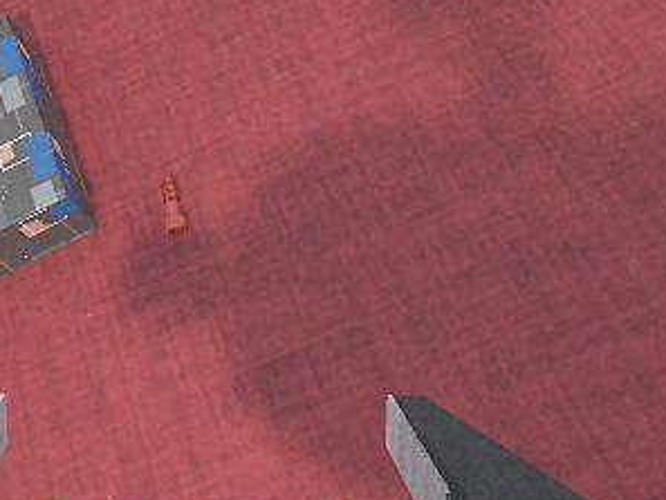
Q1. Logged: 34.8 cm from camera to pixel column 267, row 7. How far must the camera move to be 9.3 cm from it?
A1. 25.5 cm

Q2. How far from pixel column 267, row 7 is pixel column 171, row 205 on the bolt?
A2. 10.8 cm

